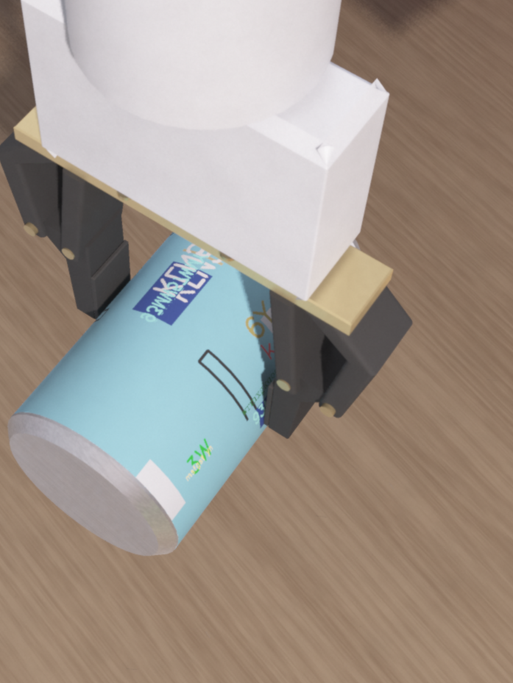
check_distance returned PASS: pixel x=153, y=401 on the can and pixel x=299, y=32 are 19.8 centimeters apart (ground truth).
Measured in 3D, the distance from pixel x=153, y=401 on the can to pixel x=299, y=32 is 19.8 centimeters.
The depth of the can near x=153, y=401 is 50.3 centimeters.
